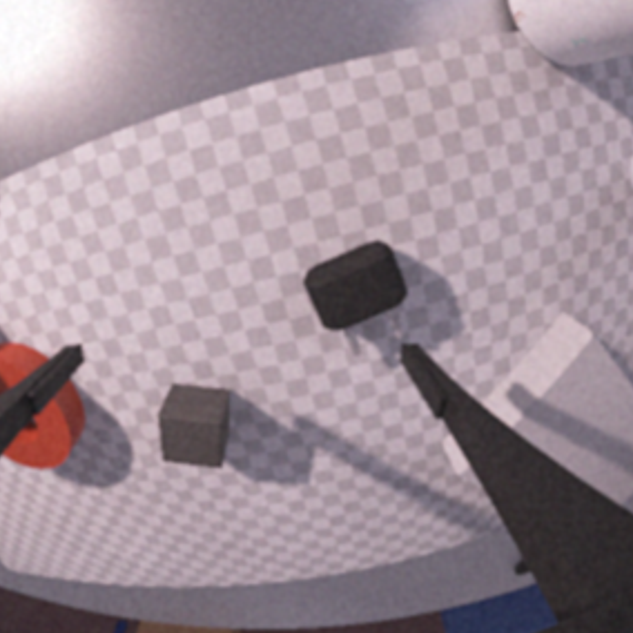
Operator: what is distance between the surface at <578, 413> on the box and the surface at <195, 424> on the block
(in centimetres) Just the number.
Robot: 17.5
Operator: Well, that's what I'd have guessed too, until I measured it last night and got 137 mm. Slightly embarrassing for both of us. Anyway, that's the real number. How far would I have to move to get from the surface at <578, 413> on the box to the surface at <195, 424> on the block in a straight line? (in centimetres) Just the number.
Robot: 13.7
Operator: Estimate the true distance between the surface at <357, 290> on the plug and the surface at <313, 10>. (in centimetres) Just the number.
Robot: 8.4
